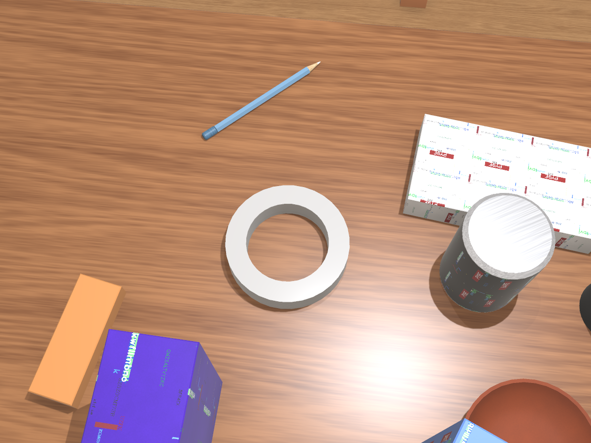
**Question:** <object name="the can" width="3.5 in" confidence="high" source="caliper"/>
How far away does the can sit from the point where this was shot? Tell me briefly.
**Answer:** The can is at a depth of 28 in.

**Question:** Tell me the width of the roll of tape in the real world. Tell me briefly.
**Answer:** Edge to edge, the roll of tape spans 5.5 in.

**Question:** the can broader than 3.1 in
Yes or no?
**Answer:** yes

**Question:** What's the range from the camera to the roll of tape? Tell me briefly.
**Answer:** The camera is separated from the roll of tape by 33.4 in.

